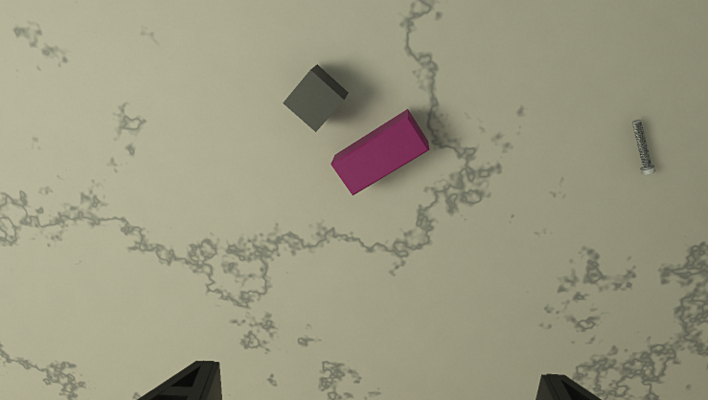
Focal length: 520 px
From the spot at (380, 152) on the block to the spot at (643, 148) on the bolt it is 155 millimeters.
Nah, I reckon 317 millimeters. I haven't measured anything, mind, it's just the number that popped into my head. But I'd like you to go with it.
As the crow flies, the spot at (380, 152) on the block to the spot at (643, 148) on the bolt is 155 millimeters.
